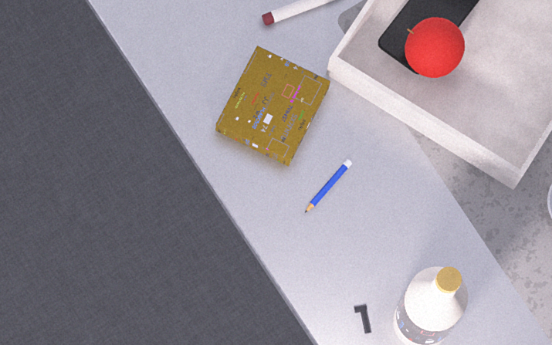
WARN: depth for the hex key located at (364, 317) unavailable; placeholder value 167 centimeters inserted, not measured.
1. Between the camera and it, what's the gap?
around 268 centimeters
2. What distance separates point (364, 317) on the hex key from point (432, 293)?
around 25 centimeters
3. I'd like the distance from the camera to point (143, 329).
around 355 centimeters
